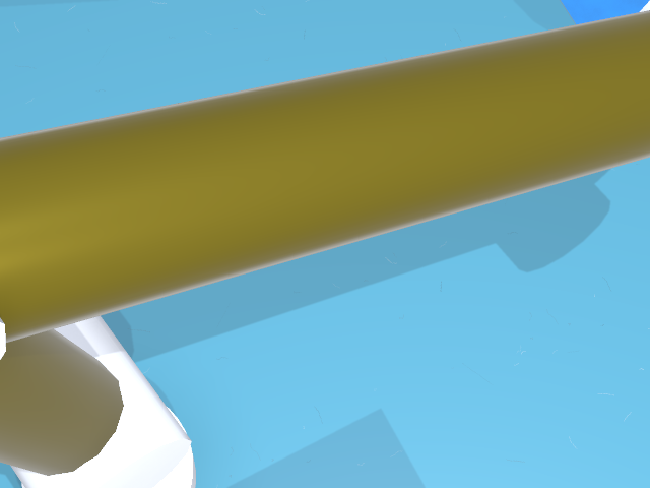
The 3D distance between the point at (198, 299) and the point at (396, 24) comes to 21.6 cm.
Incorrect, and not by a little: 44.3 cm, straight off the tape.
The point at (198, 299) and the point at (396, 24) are 44.3 cm apart.
